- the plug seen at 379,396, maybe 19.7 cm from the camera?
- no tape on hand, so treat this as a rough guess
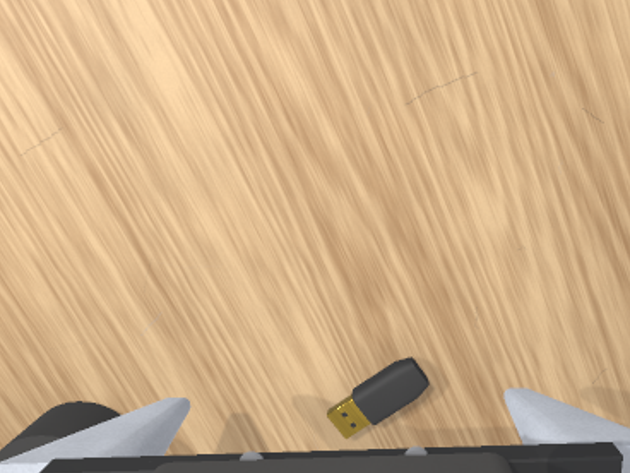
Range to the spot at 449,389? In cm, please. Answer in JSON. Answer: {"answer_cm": 18}
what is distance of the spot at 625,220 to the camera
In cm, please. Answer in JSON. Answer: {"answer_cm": 16.1}
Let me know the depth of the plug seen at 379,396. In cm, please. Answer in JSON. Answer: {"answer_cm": 17.4}
